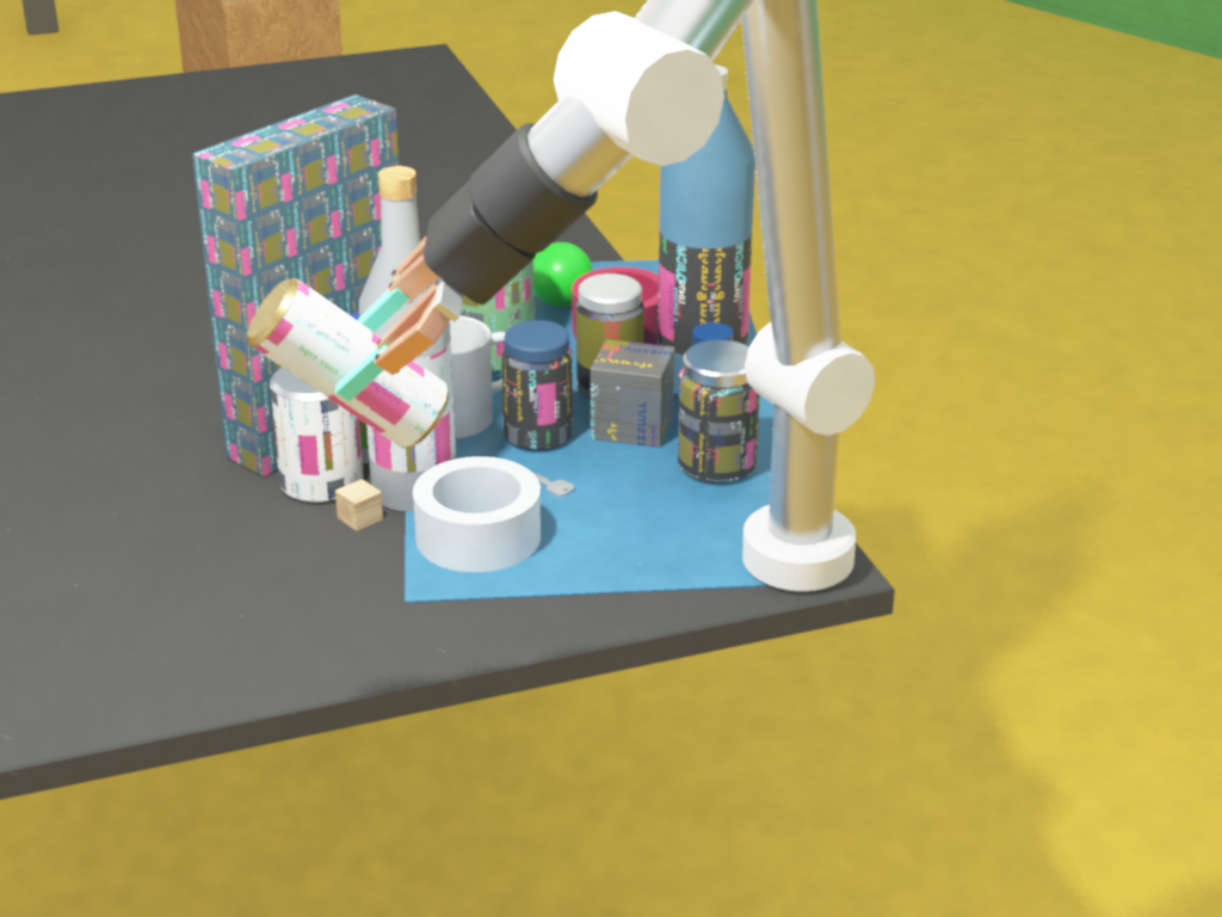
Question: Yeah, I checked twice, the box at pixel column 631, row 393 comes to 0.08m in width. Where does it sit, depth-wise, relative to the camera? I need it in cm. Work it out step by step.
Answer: Real size ≈ 8.0 cm (as stated)
Edges: (591, 388), (673, 398)
Apparent size = √((673 - 591)² + (398 - 388)²) = 83 px
Focal length ≈ 1990 px
Depth = focal length × real size / apparent size = 1990 × 8.0 / 83 = 191.8 cm
